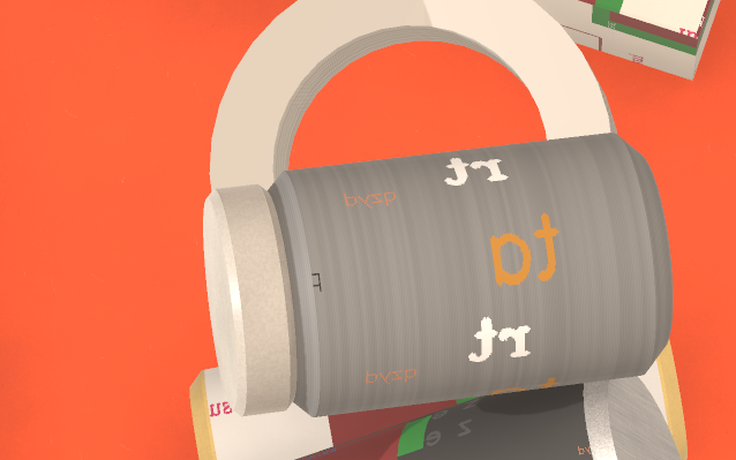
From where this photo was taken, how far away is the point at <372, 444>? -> 1.091 metres.
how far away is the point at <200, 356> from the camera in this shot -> 1.2 metres.
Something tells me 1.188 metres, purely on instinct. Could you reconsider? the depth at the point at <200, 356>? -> 1.2 metres.
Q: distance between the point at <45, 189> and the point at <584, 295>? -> 0.24 metres.
